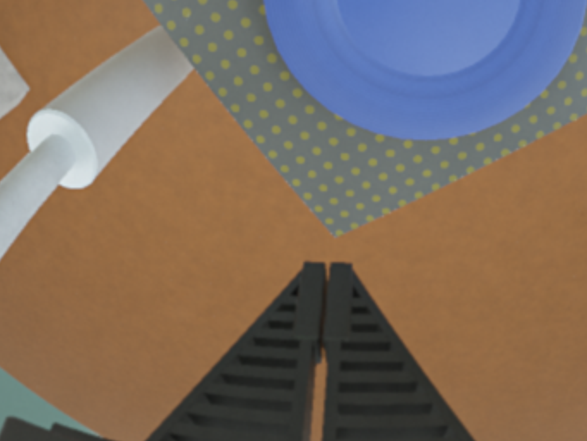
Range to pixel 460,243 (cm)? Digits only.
162.7
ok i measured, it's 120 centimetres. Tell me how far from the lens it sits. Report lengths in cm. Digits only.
120
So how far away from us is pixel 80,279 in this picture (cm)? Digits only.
159.6
